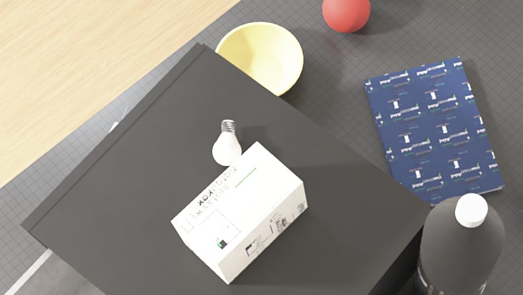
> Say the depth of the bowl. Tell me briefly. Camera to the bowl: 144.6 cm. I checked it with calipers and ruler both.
The camera sees the bowl at a depth of 144.6 cm.
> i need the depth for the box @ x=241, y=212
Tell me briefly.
The depth of the box @ x=241, y=212 is 104.2 cm.
